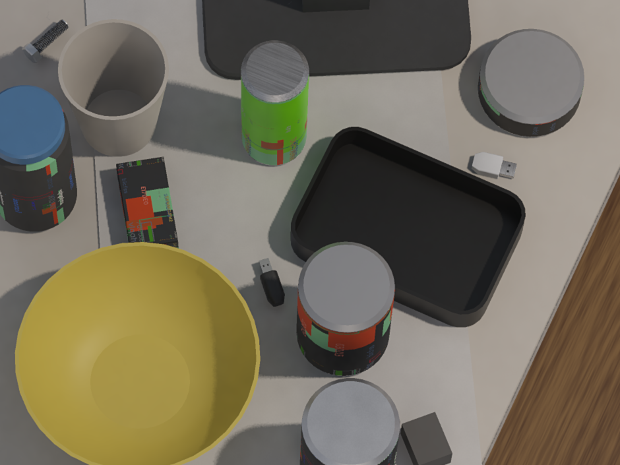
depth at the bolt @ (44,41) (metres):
2.62
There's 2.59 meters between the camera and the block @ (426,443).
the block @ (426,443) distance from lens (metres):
2.59
